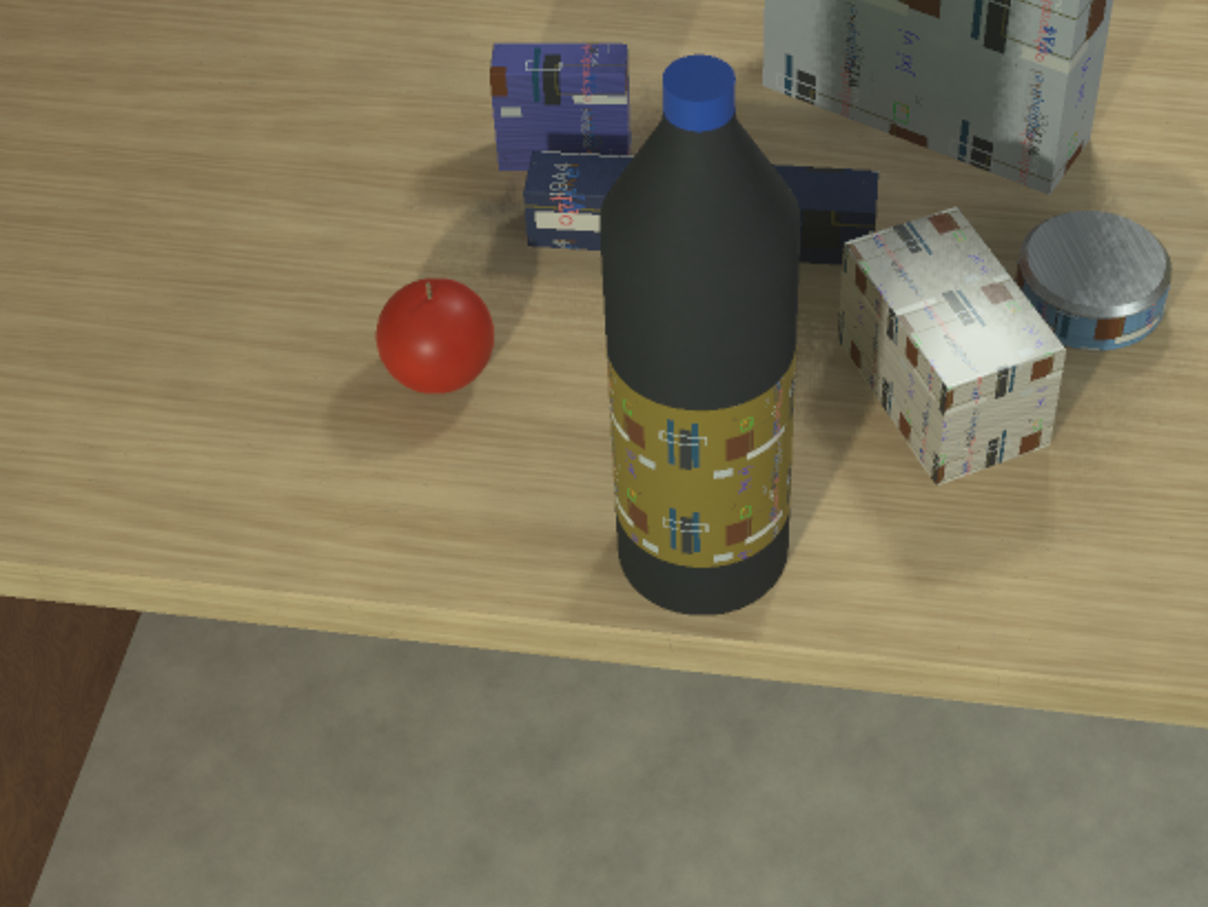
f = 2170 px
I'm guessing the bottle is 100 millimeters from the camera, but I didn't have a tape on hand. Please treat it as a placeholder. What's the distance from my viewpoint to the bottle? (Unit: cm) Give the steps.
Actual size: about 8.4 cm
Edge pixels: (606, 335), (794, 335)
Size in pixels = 794 - 606 = 188 px
Depth = focal length * actual size / size in pixels = 2170 * 8.4 / 188 = 97.0 cm
